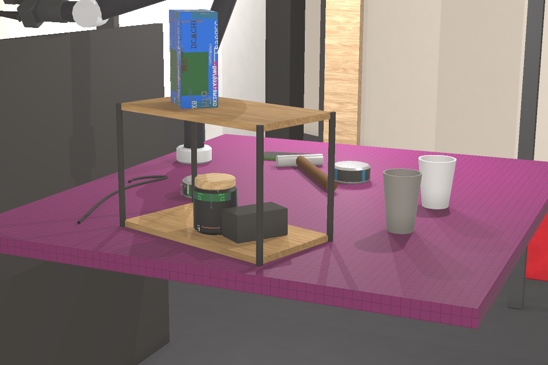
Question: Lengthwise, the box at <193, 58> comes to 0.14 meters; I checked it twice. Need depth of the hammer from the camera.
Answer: 1.78 meters

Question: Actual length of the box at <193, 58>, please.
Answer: 0.14 meters

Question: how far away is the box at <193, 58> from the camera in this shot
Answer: 1.32 meters

